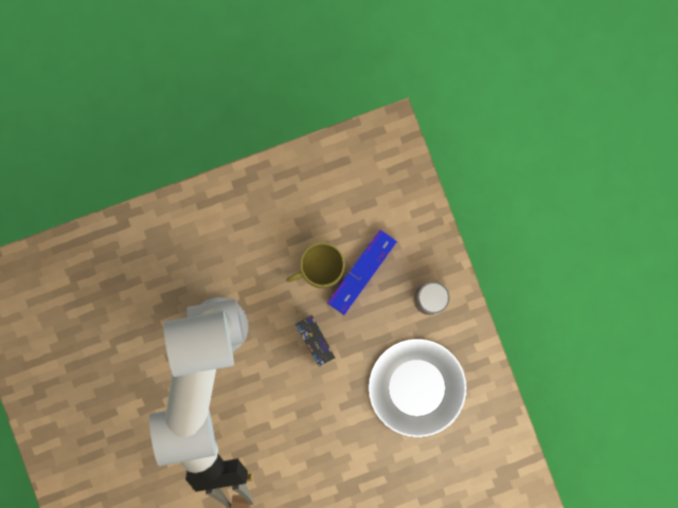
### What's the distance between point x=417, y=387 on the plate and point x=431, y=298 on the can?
I get 0.22 m.

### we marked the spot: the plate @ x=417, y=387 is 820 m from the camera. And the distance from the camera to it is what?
About 3.13 m, going by the photo. Is 820 m a typo?

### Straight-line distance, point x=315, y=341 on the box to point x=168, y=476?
Approximately 0.45 m.

